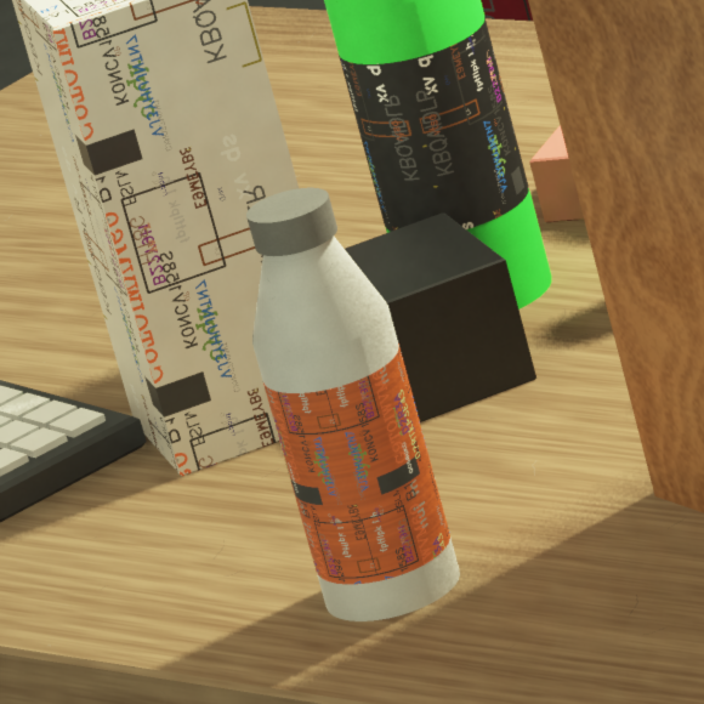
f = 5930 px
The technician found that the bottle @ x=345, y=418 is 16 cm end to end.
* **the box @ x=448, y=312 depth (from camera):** 231 cm
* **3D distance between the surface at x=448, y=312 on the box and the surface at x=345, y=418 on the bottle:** 19 cm
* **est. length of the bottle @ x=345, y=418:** 16 cm
